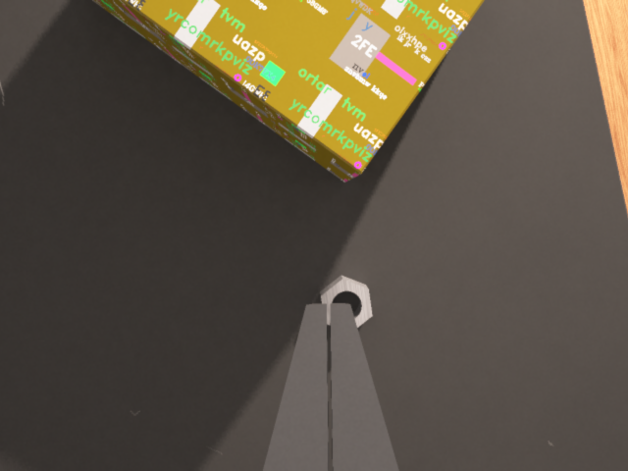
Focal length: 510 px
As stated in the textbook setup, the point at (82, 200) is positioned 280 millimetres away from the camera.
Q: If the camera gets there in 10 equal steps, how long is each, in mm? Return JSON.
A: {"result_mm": 28}
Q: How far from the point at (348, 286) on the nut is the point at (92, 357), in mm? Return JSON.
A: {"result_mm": 145}
